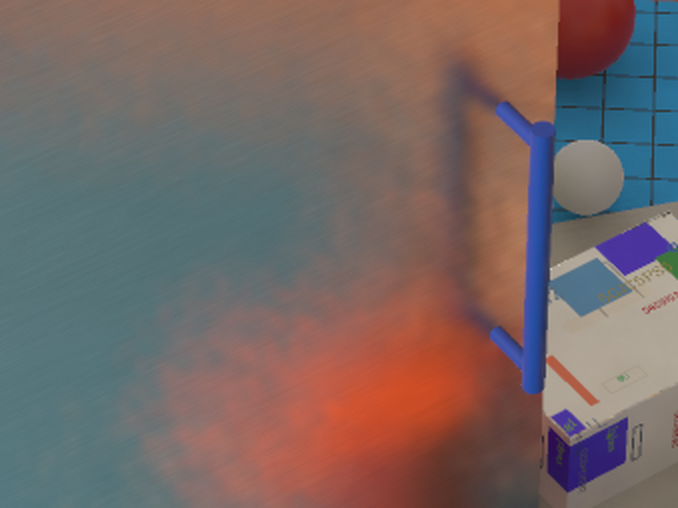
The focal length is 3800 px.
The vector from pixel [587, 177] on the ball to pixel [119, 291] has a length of 0.6 m.
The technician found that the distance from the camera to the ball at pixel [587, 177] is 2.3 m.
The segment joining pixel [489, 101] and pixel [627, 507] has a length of 0.4 m.
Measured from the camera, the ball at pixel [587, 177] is 2.3 m away.
